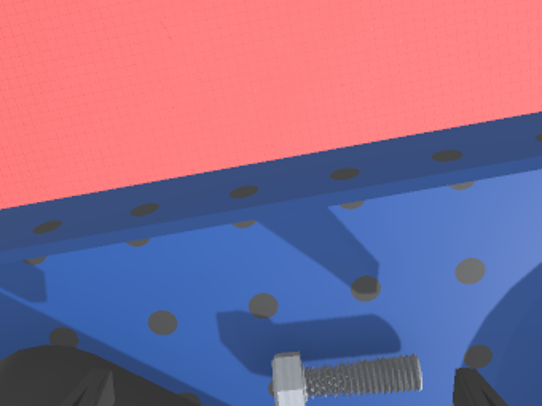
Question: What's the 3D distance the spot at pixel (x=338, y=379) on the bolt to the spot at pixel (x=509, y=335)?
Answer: 1.6 inches

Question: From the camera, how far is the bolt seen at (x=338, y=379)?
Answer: 5.4 inches

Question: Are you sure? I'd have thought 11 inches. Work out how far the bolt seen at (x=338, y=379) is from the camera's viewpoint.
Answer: 5.4 inches

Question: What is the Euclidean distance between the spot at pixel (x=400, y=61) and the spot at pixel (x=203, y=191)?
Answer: 36.1 inches

